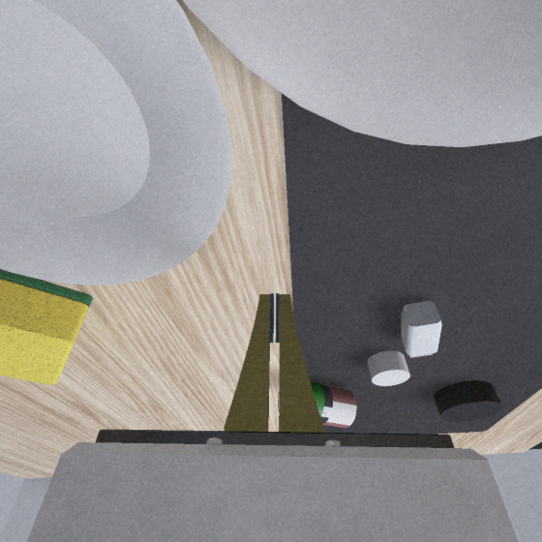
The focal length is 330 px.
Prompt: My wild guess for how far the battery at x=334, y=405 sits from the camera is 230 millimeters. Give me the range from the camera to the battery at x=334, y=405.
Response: About 275 millimeters from the camera.

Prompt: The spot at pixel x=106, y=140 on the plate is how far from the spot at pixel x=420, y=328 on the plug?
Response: Approximately 189 millimeters.

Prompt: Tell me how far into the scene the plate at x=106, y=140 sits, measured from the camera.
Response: 124 millimeters.

